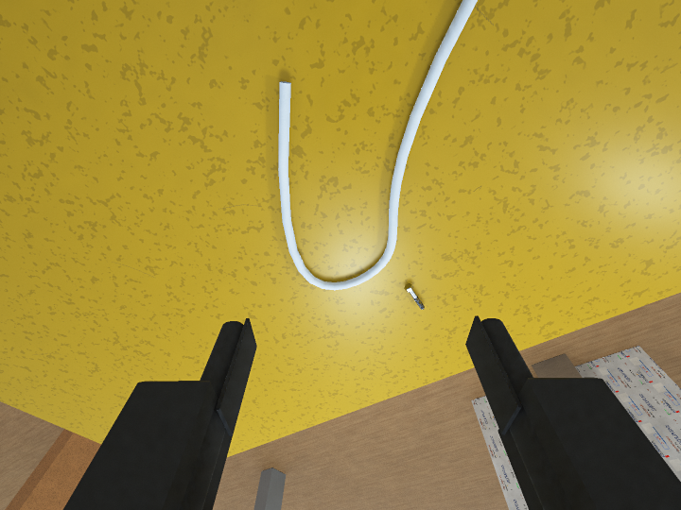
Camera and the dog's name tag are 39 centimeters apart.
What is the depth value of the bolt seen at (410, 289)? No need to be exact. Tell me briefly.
25 centimeters, roughly.
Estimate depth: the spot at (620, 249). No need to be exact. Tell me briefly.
Close to 23 centimeters.
